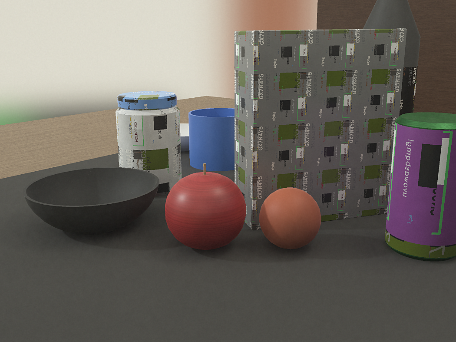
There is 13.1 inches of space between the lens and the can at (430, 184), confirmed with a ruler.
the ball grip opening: 1.7 inches.
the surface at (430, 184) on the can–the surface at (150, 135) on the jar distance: 10 inches.
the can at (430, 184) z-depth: 13.1 inches.
